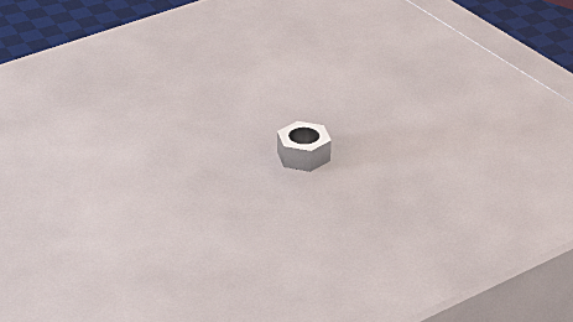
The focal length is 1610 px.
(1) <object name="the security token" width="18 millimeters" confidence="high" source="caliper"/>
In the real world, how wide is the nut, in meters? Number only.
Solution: 0.021
